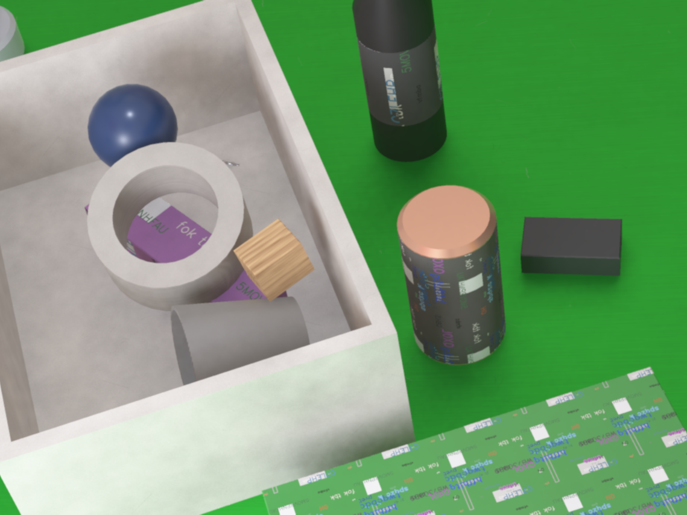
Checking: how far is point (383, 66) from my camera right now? 45.5 in
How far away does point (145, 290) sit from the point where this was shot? 42.2 in
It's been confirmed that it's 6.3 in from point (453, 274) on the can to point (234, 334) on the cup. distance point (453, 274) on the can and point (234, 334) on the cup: 6.3 in
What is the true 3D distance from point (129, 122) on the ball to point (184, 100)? 6.4 in
